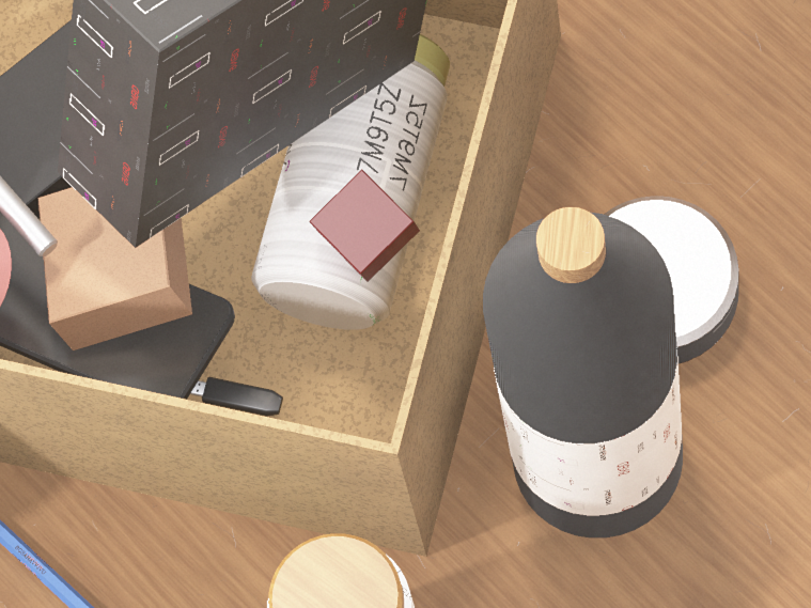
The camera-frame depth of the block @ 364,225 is 1.86 meters.
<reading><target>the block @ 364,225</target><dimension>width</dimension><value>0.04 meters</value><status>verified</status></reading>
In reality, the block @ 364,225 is 0.04 meters wide.
